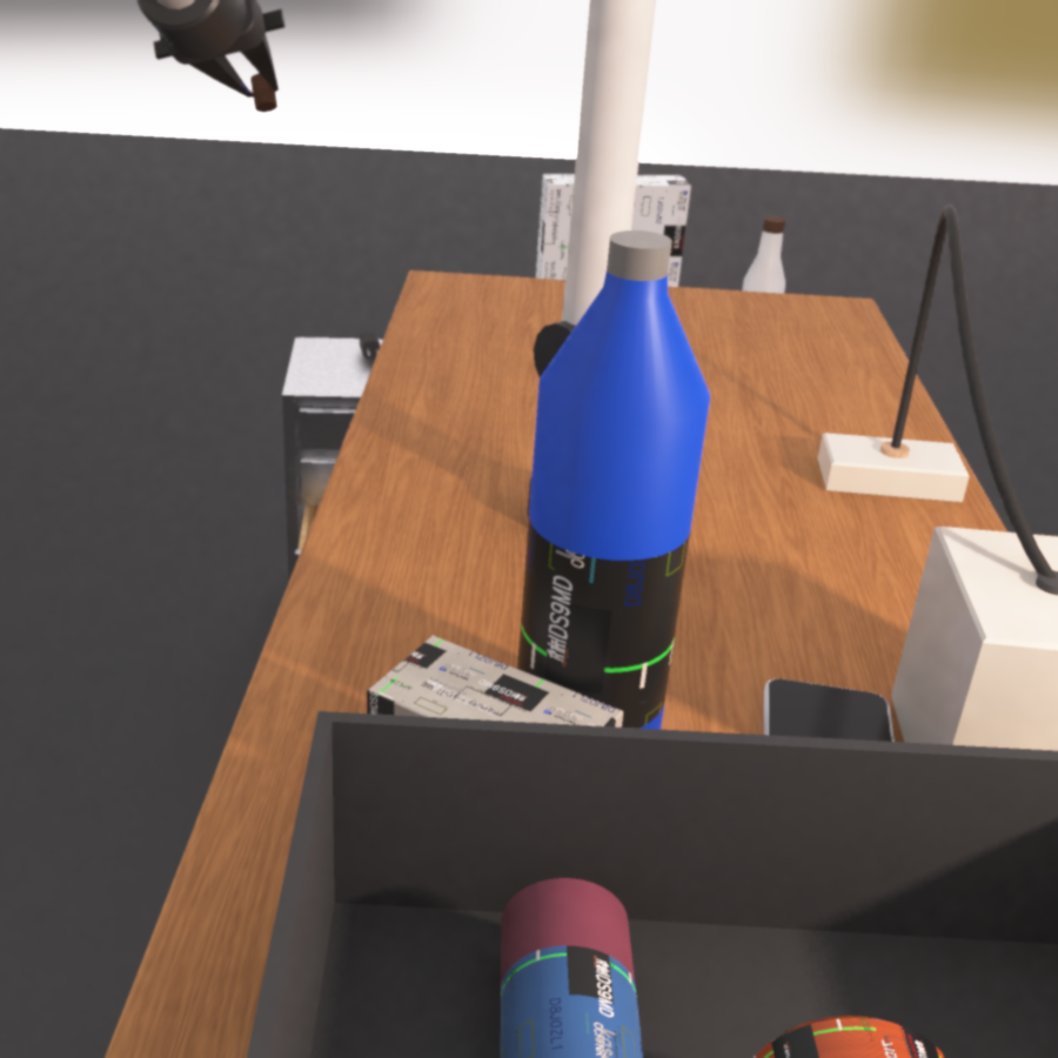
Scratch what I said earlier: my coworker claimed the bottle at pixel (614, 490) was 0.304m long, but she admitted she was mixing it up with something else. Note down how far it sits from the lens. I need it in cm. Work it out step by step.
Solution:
True size ≈ 25.1 cm
Endpoints: (579, 694), (648, 231)
Size in pixels = √((648 − 579)² + (694 − 231)²) = 468 px
Focal length ≈ 1270 px
Distance from the camera = focal length × true size ÷ size in pixels = 1270 × 25.1 ÷ 468 = 68.1 cm
